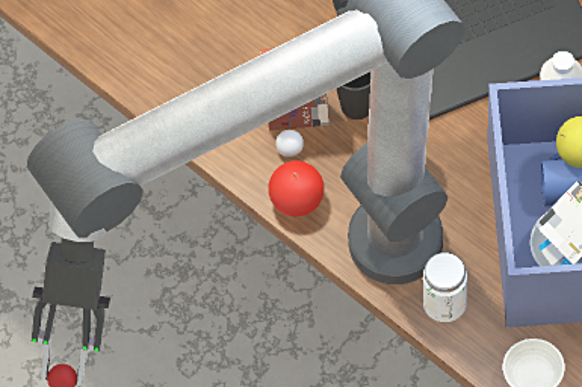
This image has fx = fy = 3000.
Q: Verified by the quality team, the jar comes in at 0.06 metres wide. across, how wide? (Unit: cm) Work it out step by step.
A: Real span ≈ 6.0 cm (given)
No estimate is needed, so the answer is 6.0 cm.
